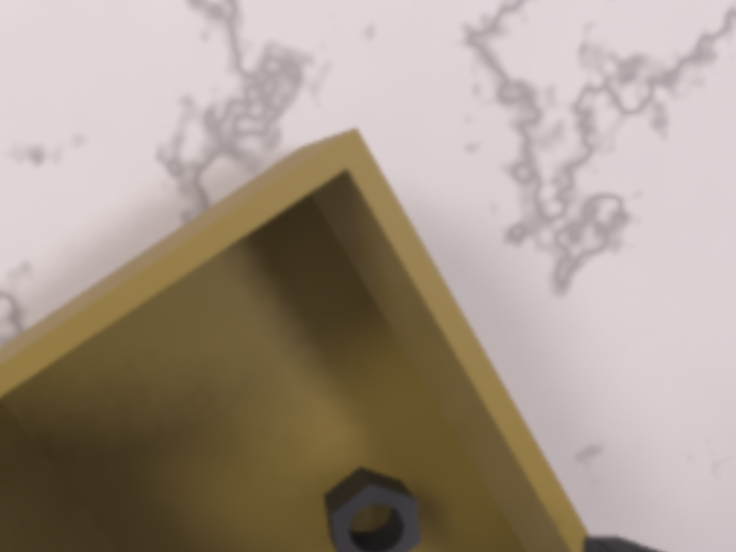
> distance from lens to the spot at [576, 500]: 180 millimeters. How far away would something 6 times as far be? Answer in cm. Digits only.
108
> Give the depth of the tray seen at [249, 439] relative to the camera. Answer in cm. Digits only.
15.3
